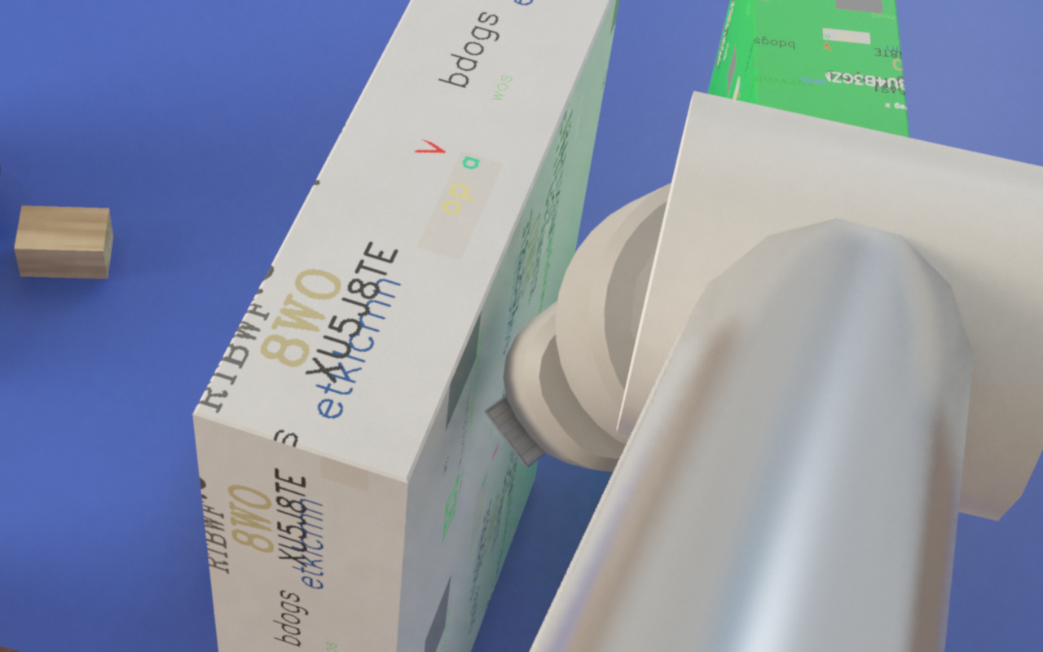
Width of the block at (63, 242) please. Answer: 44mm
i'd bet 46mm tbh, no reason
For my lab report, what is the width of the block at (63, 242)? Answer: 44mm
